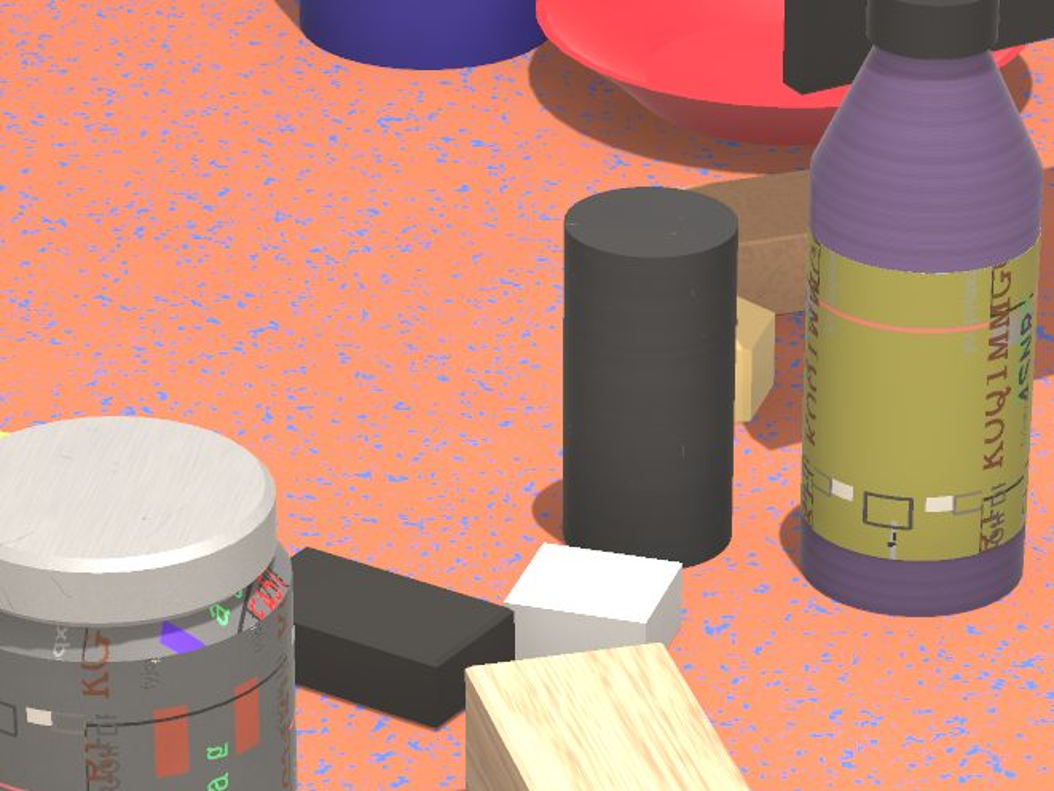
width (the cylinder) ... 4 cm
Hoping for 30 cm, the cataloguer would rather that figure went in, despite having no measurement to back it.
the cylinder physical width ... 4 cm
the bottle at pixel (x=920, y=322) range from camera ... 120 cm
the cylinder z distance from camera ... 123 cm
